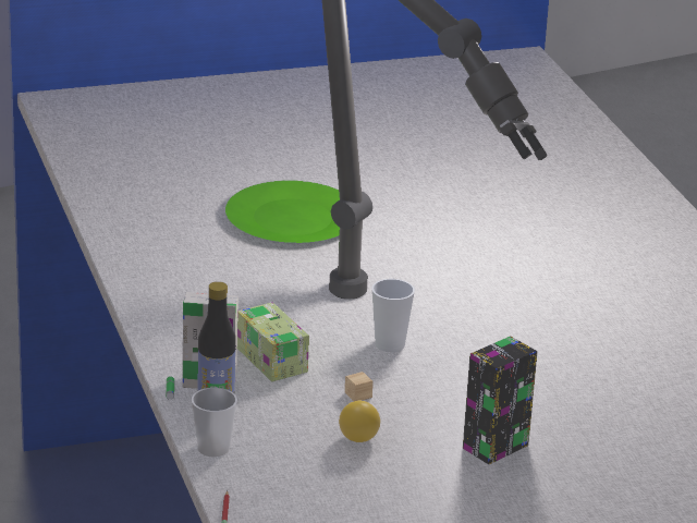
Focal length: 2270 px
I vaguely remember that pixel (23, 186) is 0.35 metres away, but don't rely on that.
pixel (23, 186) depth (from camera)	4.87 metres.
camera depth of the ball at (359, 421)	3.6 metres.
